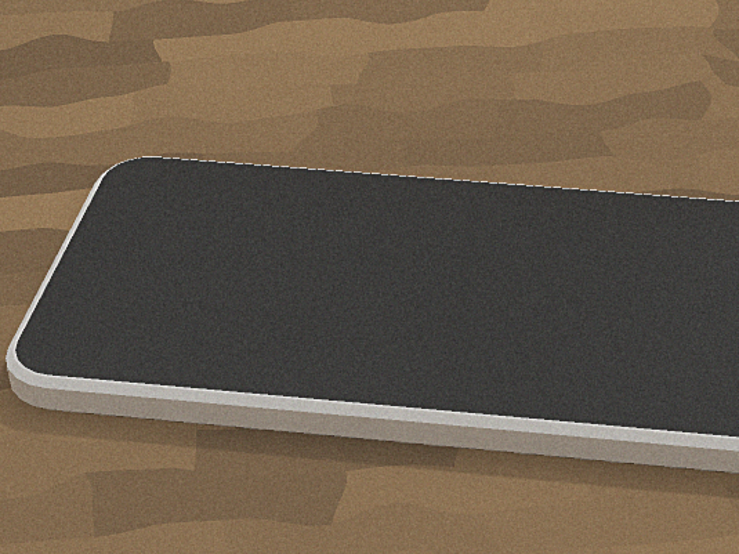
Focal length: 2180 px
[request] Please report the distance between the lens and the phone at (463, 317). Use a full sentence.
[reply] Seen from the camera, the phone at (463, 317) lies at a depth of 411mm.
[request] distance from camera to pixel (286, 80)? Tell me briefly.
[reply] The depth at pixel (286, 80) is 499mm.
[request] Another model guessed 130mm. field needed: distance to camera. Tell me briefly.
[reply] The depth at pixel (286, 80) is 499mm.
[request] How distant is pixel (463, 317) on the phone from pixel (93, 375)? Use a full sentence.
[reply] A straight line from pixel (463, 317) on the phone to pixel (93, 375) would be 70mm long.
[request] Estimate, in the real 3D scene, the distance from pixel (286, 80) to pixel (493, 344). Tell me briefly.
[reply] The distance from pixel (286, 80) to pixel (493, 344) is 119mm.
